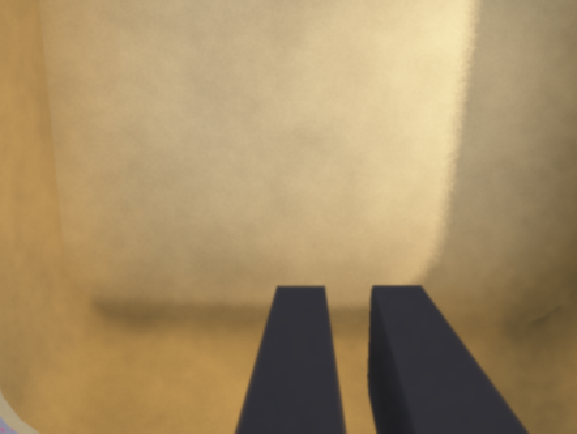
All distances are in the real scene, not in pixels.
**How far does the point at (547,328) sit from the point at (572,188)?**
65 mm

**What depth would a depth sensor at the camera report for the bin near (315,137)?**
286 mm

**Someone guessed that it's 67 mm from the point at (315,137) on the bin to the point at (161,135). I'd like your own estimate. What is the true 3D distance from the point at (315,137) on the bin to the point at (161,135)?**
63 mm

